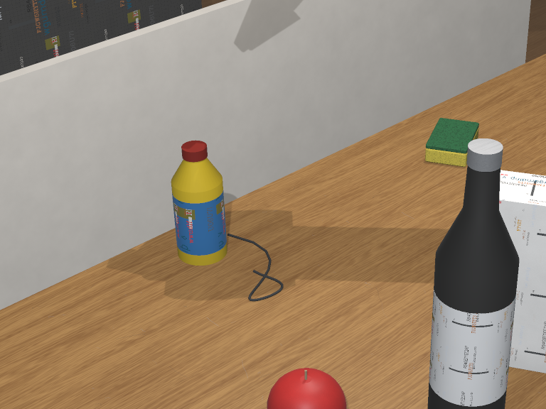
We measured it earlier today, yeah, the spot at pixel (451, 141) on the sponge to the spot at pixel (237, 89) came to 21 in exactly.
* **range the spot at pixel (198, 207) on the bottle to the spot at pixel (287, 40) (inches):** 31
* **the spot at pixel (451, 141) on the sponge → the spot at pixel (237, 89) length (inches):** 21
